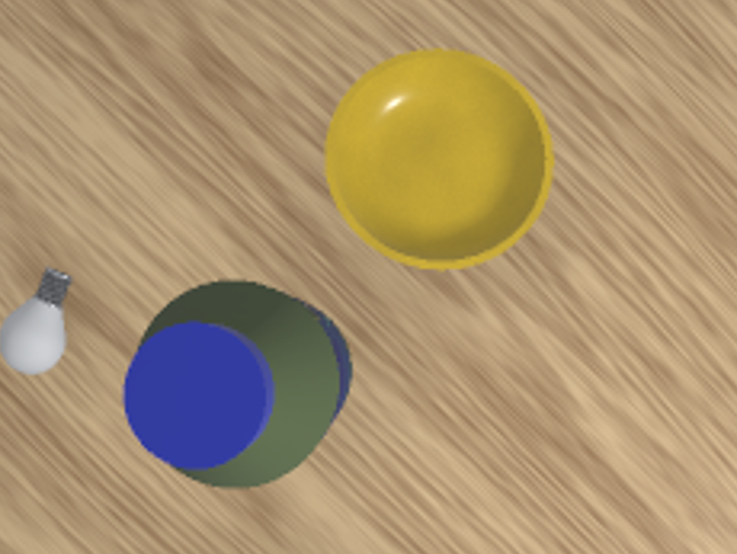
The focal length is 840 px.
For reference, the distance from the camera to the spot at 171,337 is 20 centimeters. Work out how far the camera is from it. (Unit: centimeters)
20 centimeters.
